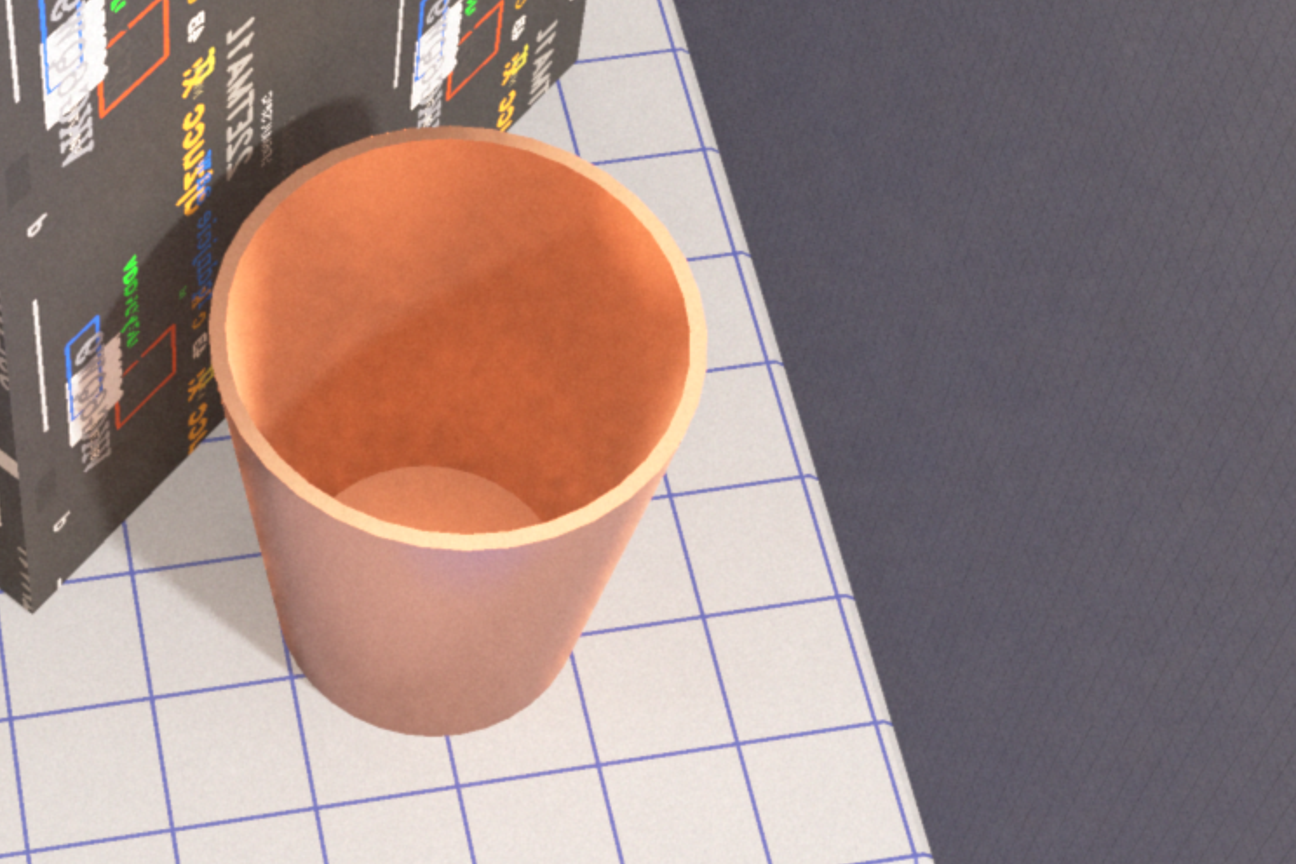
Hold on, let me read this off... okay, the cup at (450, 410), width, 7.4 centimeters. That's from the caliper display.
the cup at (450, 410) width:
7.4 centimeters
